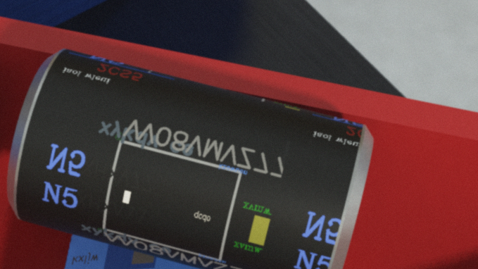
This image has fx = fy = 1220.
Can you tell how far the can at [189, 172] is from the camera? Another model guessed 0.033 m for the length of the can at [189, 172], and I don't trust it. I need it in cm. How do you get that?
Physical size ≈ 12.1 cm
Edges: (15, 129), (356, 216)
Size in the image = √((356 - 15)² + (216 - 129)²) = 352 px
Depth = focal length · physical size / size in the image = 1220 · 12.1 / 352 = 41.9 cm
